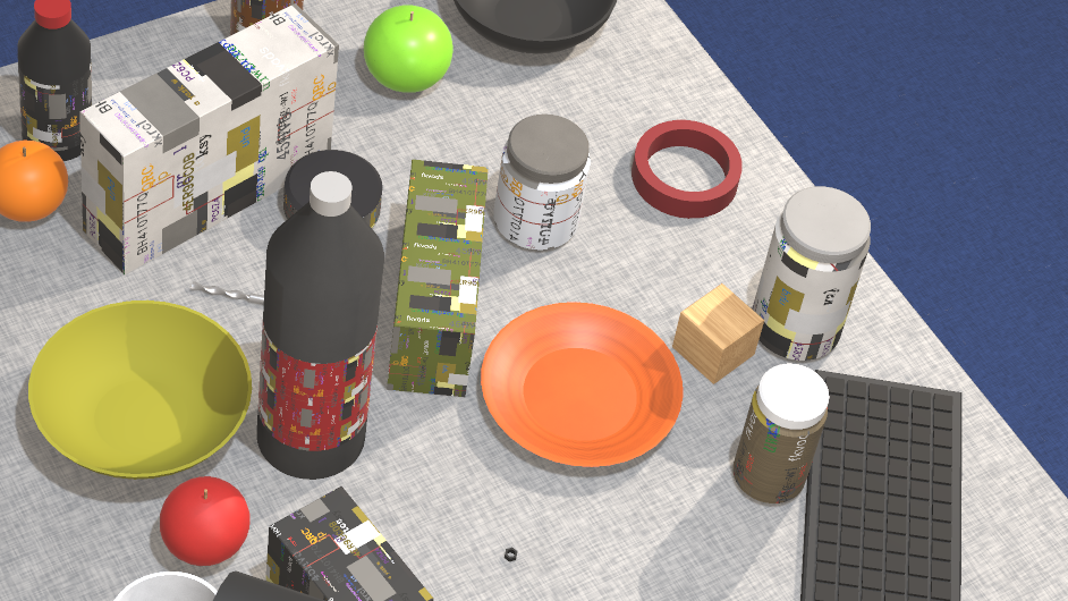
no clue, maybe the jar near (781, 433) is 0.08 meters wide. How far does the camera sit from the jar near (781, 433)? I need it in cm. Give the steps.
Real span ~ 6.0 cm
Endpoints: (745, 422), (817, 444)
Span in pixels = sqrt((817 - 745)**2 + (444 - 422)**2) = 75 px
Focal length ~ 2570 px
Depth = focal length * real span / span in pixels = 2570 * 6.0 / 75 = 205.6 cm
